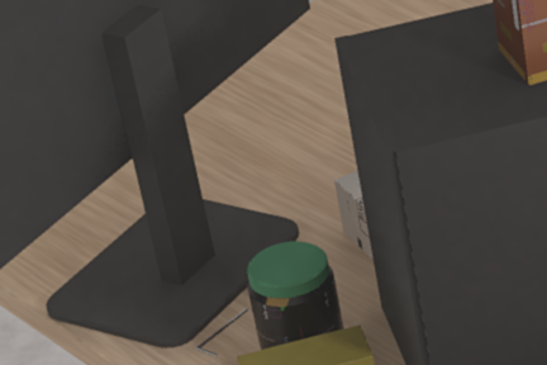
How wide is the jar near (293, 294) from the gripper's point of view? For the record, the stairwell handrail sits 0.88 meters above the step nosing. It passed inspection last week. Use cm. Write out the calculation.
Depth: about 212.0 cm
Endpoints: (250, 300), (335, 282)
Size in the image = sqrt((335 - 250)^2 + (300 - 282)^2) = 87 px
Focal length: about 2380 px
True size = depth * size in the image / focal length = 212.0 * 87 / 2380 = 7.7 cm
